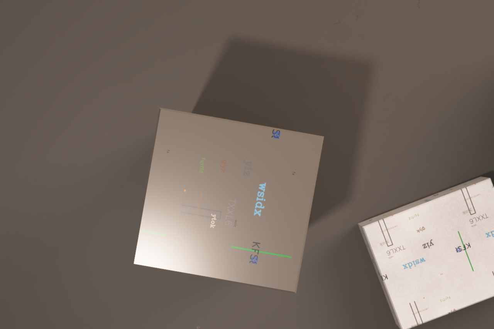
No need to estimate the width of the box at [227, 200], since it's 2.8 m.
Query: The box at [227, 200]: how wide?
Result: It looks closer to 2.8 inches, so I'd double-check that 2.8 m.
